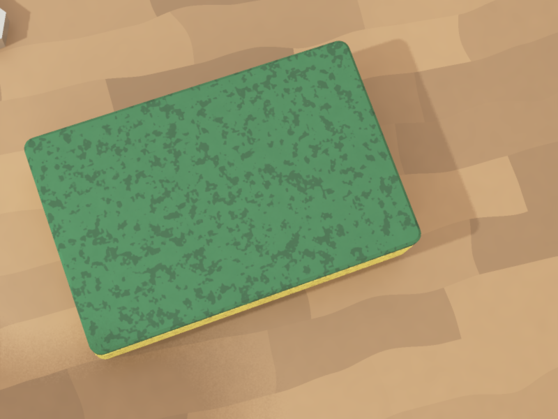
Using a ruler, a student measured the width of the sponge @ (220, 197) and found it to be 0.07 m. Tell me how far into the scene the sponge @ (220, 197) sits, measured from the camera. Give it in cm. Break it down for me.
Actual span = 7.0 cm (from the question)
Edges: (188, 88), (260, 304)
Span in pixels = √((260 − 188)² + (304 − 88)²) = 228 px
Focal length ≈ 1090 px
Distance from the camera = focal length × actual span / span in pixels = 1090 × 7.0 / 228 = 33.5 cm
